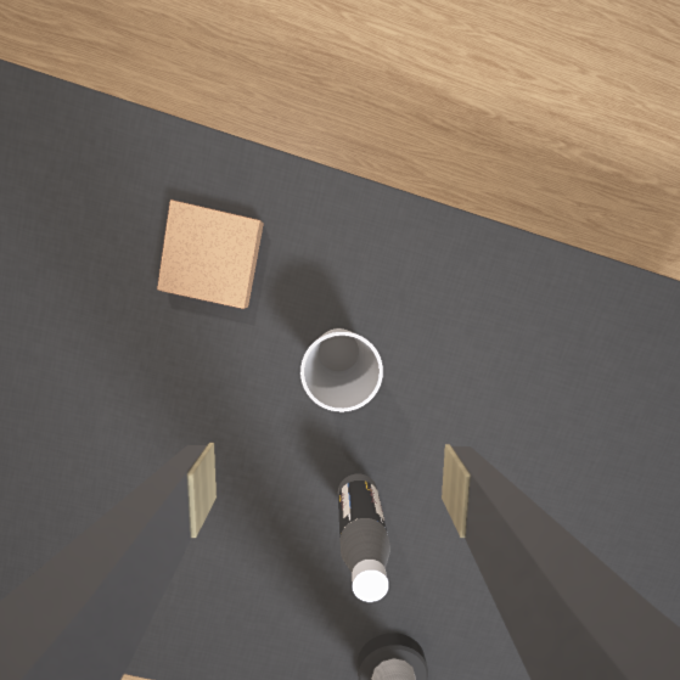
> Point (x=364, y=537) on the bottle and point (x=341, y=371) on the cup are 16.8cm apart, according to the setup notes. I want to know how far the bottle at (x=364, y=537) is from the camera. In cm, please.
The distance from the camera to the bottle at (x=364, y=537) is 36.6cm.
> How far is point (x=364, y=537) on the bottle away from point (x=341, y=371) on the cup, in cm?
Straight-line distance, point (x=364, y=537) on the bottle to point (x=341, y=371) on the cup: 16.8cm.
